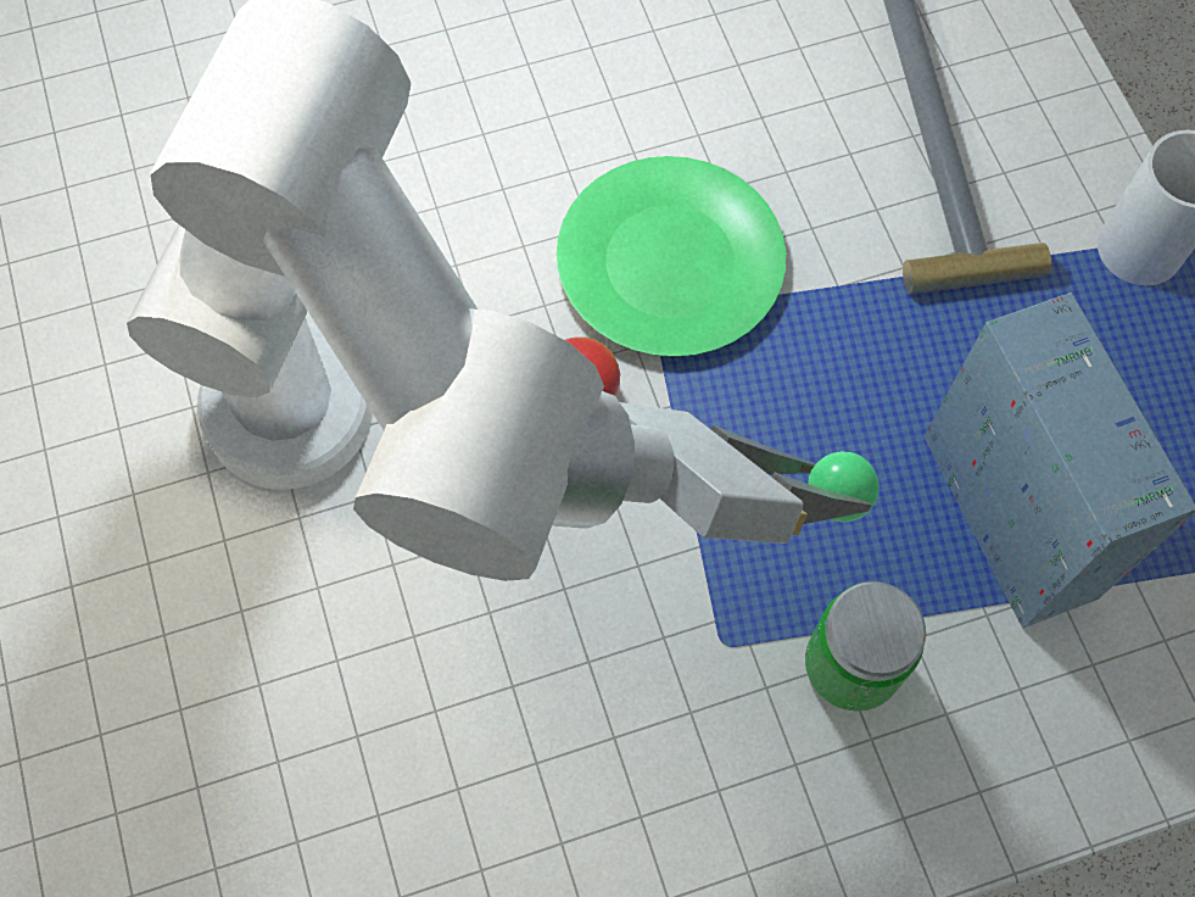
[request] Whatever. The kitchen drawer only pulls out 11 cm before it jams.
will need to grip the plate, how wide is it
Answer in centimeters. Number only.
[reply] 17.9
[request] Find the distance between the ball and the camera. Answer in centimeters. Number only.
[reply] 86.6
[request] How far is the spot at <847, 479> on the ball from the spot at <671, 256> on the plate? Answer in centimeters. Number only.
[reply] 34.6
